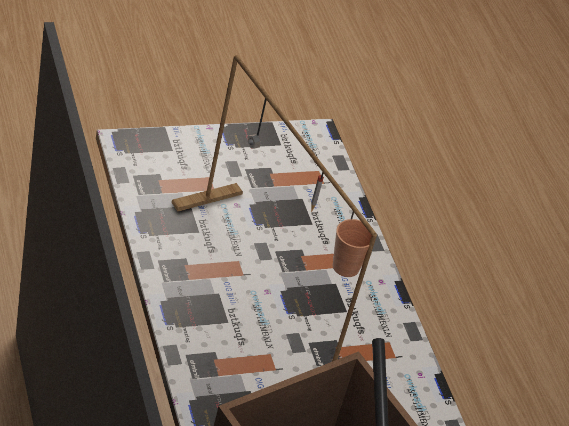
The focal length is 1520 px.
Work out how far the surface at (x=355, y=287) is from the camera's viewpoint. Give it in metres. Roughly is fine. 2.8 metres
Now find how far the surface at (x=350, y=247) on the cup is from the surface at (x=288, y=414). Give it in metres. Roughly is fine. 0.3 metres
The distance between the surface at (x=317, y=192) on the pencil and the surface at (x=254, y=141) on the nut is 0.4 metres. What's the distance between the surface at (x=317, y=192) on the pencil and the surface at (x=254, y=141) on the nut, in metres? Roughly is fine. 0.4 metres
